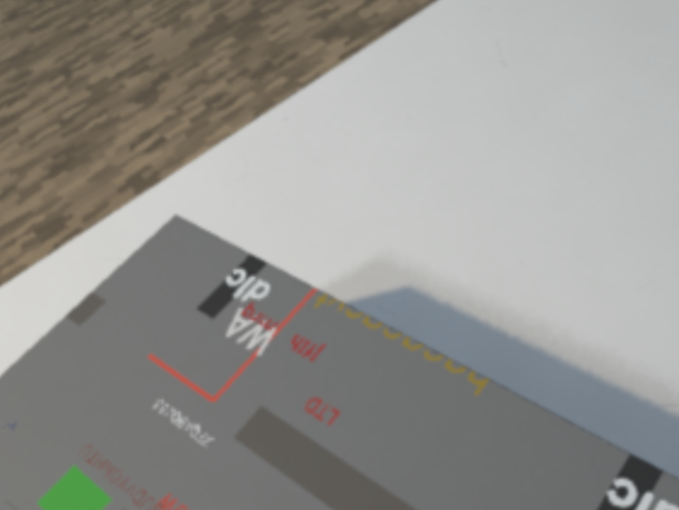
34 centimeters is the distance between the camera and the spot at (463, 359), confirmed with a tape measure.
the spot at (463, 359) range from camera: 34 centimeters
